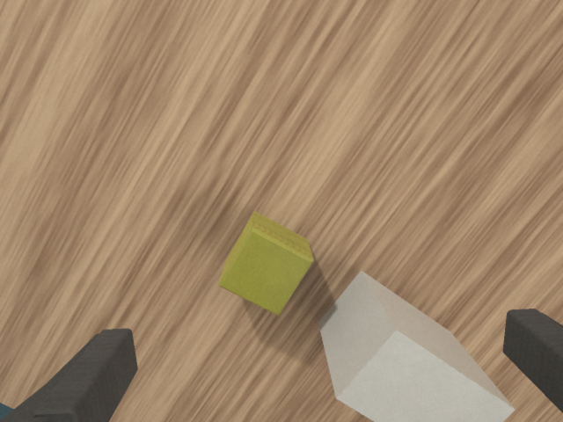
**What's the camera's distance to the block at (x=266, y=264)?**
around 18.4 cm

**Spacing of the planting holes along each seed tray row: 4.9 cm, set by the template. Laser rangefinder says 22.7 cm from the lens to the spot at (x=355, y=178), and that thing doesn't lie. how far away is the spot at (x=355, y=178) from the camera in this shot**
22.7 cm

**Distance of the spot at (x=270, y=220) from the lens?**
around 22.8 cm

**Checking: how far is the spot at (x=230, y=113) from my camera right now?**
around 21.6 cm

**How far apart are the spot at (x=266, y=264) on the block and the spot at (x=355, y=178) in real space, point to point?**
around 7.7 cm

